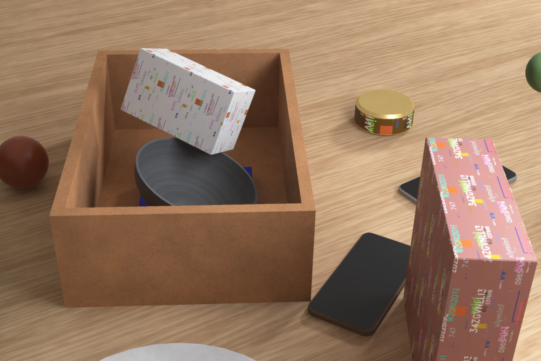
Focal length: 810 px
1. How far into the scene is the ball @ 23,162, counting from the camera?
Depth: 99 centimeters.
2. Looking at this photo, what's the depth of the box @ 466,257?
Roughly 60.9 centimeters from the viewpoint.
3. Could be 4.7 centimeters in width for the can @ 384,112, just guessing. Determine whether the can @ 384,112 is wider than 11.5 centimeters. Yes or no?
No
